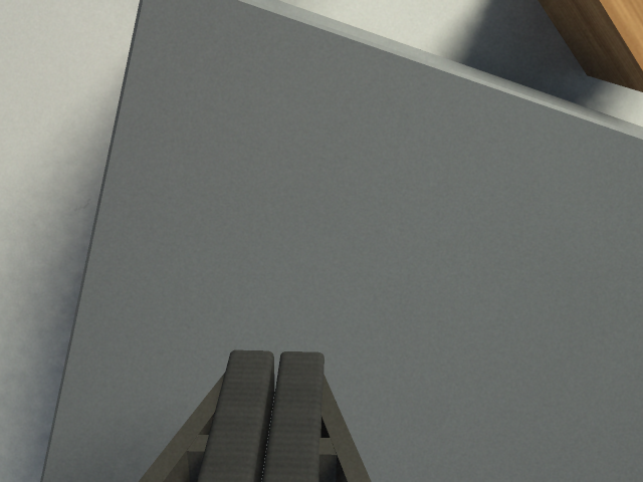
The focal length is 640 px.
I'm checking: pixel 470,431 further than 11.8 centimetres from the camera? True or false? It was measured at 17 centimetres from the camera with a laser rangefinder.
true

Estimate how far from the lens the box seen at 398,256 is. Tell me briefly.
The depth is 15.1 centimetres.

